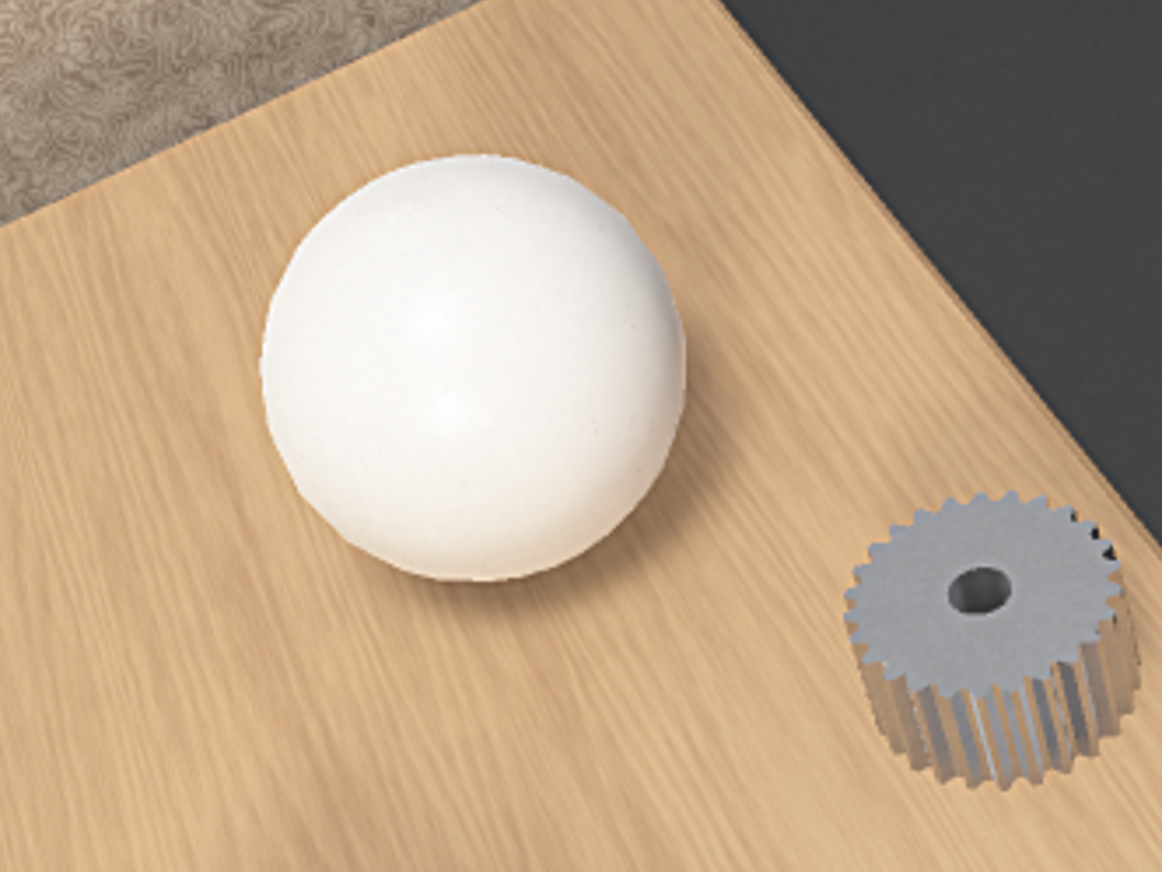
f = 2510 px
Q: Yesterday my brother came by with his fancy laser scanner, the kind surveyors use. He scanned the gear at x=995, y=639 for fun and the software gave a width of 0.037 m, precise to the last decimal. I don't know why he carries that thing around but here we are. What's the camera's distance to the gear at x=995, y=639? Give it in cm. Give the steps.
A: Real span ≈ 3.7 cm (as stated)
Endpoints: (857, 669), (1128, 614)
Span in the image = √((1128 − 857)² + (669 − 614)²) = 277 px
Distance = focal length × real span / span in the image = 2510 × 3.7 / 277 = 33.5 cm
